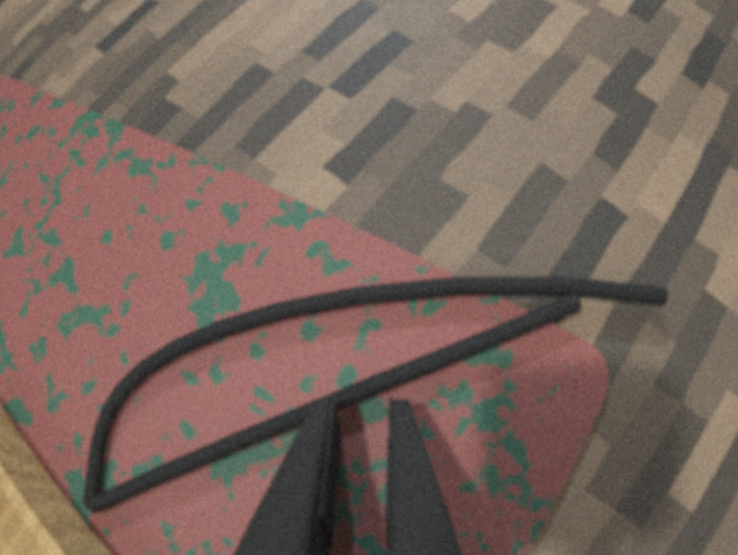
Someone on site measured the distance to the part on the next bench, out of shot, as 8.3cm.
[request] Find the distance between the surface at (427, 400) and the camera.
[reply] Around 13cm
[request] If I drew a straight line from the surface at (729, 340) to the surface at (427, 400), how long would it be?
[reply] Around 9cm
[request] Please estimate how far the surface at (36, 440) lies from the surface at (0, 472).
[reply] Around 2cm
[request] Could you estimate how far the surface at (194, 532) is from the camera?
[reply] Around 12cm
